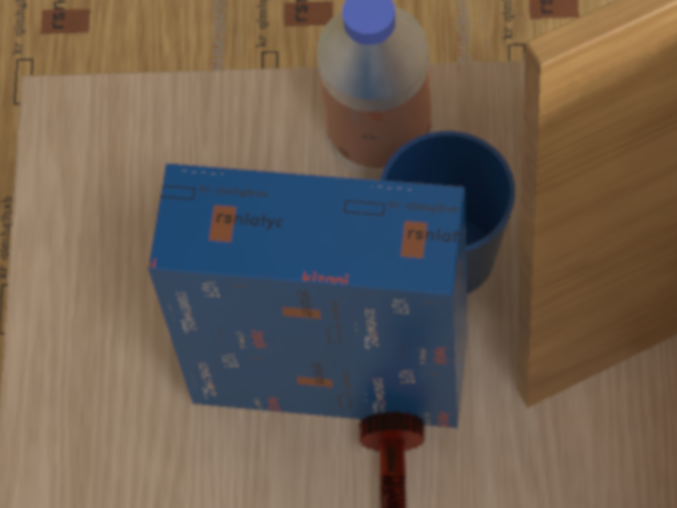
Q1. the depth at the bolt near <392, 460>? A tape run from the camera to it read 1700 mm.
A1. 1700 mm

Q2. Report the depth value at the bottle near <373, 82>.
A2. 1707 mm

